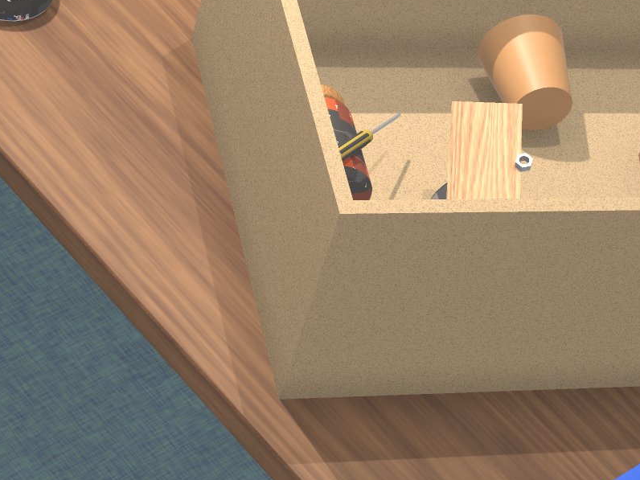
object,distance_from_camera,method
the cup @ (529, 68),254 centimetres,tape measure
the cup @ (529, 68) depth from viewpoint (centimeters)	254
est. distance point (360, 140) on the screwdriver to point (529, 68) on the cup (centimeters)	23
